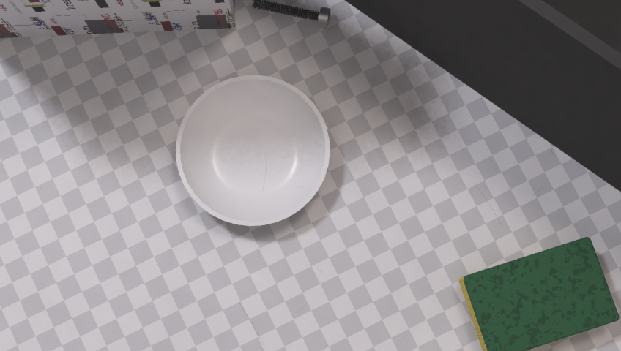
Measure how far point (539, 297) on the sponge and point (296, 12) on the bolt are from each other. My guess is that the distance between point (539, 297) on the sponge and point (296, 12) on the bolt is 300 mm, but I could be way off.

approx 262 mm

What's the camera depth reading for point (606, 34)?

Its depth is about 664 mm.

